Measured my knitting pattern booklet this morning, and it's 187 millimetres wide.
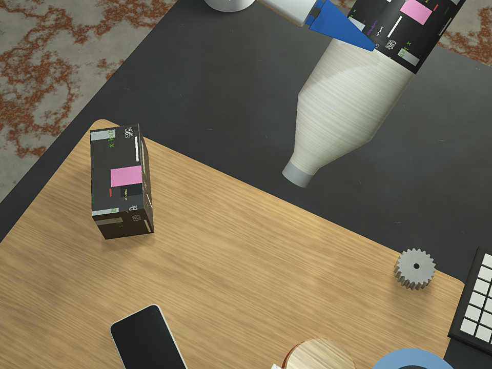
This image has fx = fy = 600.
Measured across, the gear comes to 47 millimetres.
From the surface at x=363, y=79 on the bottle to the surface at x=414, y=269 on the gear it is 308 millimetres.
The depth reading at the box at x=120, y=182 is 772 millimetres.
